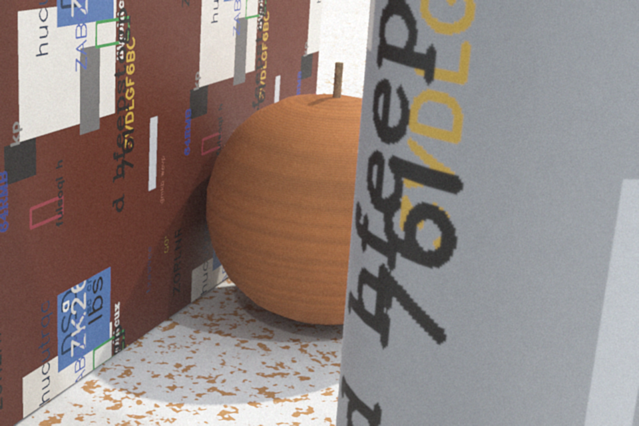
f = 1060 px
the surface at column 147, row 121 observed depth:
28.2cm
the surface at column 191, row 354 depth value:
29.2cm
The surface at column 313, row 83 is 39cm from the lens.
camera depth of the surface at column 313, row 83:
39cm
